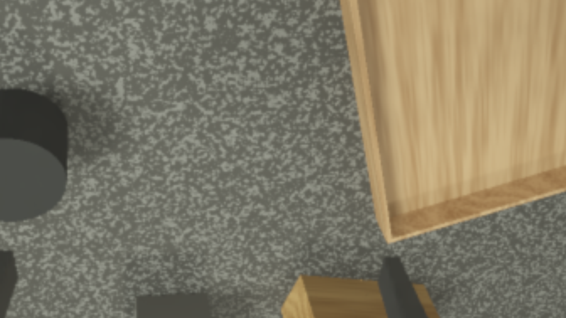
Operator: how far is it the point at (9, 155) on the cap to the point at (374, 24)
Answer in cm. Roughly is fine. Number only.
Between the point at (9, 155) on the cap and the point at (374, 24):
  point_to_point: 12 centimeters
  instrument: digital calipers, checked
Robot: 12
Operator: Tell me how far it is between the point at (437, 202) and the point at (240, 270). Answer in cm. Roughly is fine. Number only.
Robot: 9
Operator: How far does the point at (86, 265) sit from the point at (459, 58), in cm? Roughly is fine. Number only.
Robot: 16
